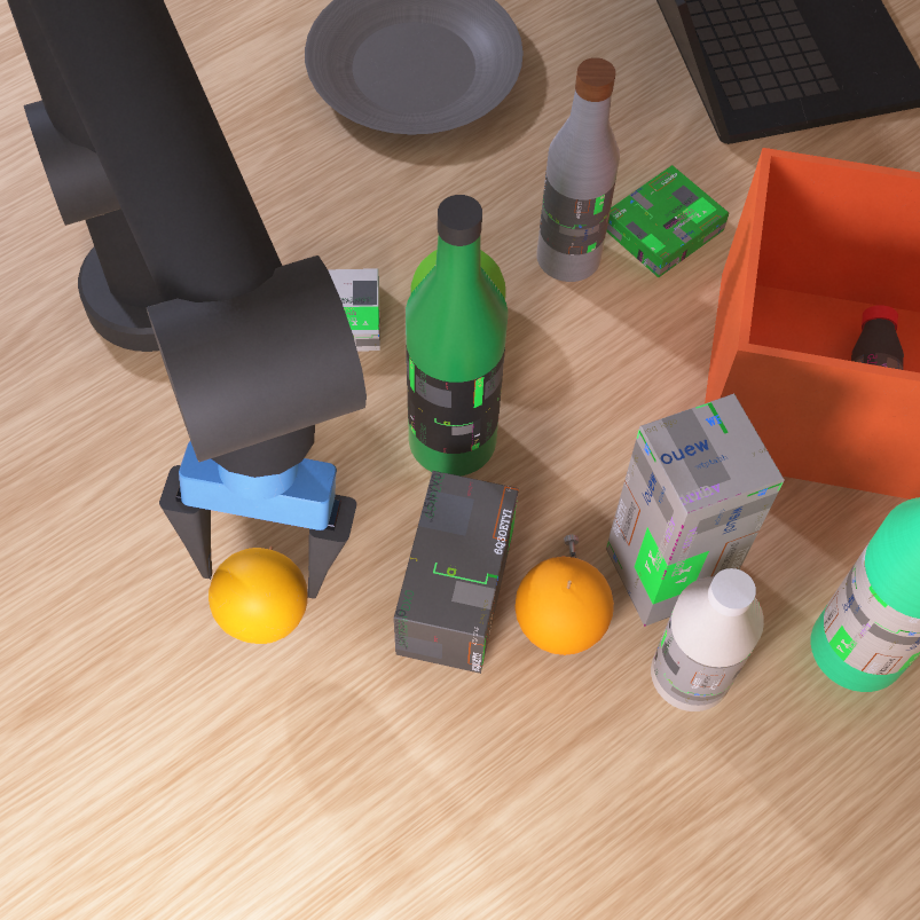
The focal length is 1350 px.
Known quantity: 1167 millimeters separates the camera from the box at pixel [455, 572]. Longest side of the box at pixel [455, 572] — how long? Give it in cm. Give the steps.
Depth = 116.7 cm (from the question)
Edge pixels: (433, 663), (475, 478)
Apparent size = √((475 − 433)² + (663 − 478)²) = 190 px
Actual size = depth × apparent size / focal length = 116.7 × 190 / 1350 = 16.4 cm
